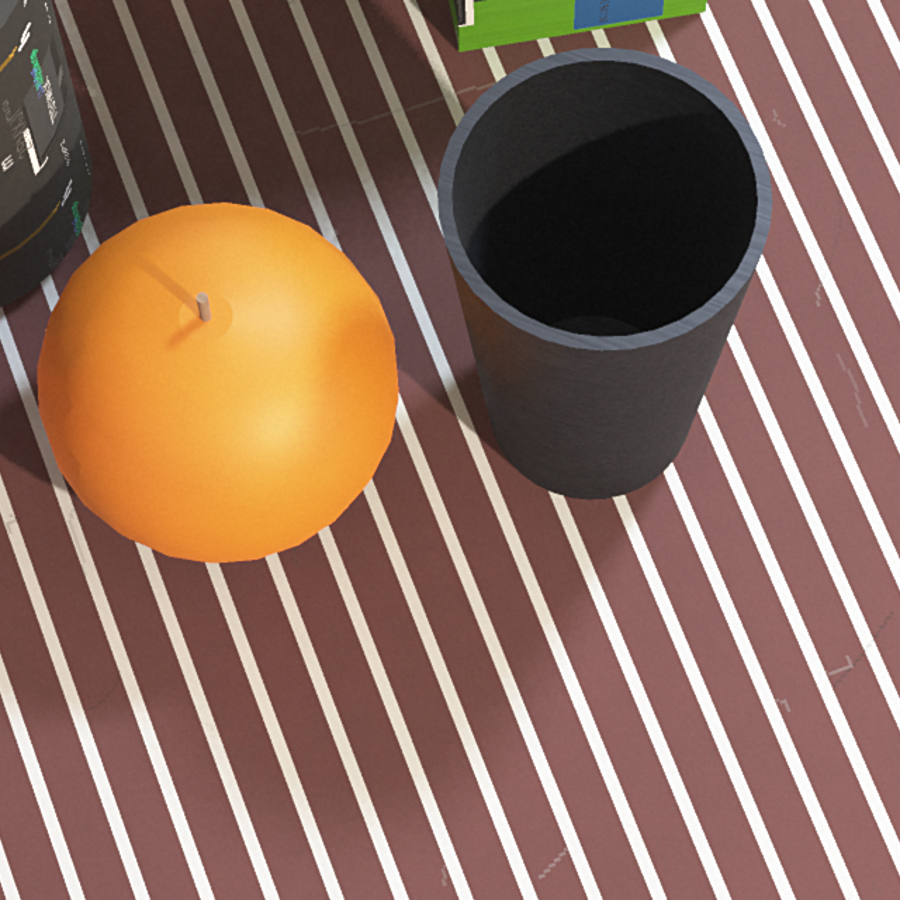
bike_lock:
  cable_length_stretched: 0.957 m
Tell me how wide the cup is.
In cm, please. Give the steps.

Depth ~ 69.8 cm
Endpoints: (461, 306), (768, 228)
Size in pixels = sqrt((768 - 461)**2 + (306 - 228)**2) = 317 px
Focal length ~ 3370 px
True size = depth * size in pixels / focal length = 69.8 * 317 / 3370 = 6.6 cm
